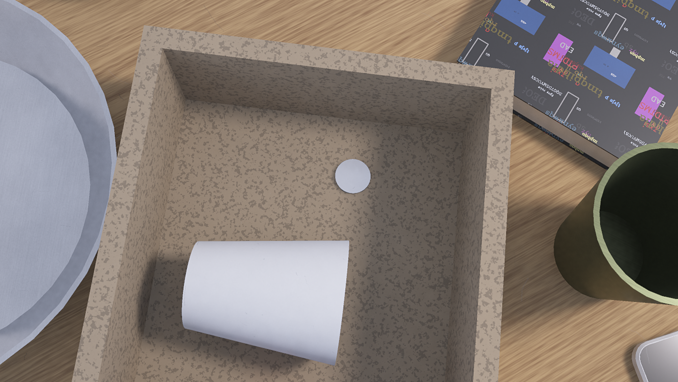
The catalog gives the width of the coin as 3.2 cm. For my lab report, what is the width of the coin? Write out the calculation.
Actual size = 3.2 cm (your figure)
Answer: 3.2 cm
